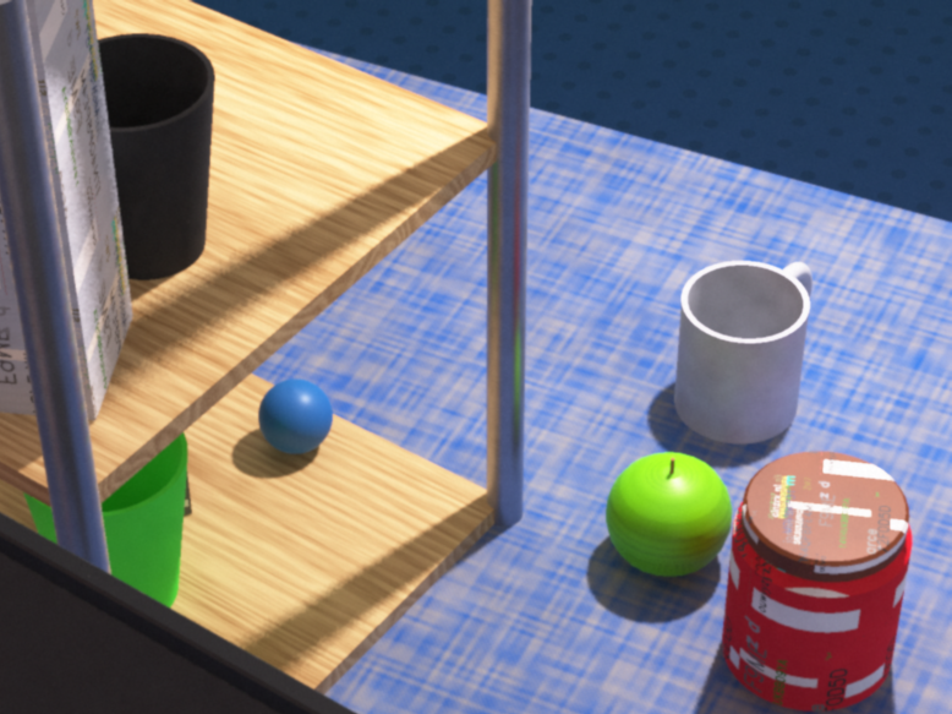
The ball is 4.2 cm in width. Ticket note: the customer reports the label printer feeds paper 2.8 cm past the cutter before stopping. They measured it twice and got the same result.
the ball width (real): 4.2 cm
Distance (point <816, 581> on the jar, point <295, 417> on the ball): 32.8 cm
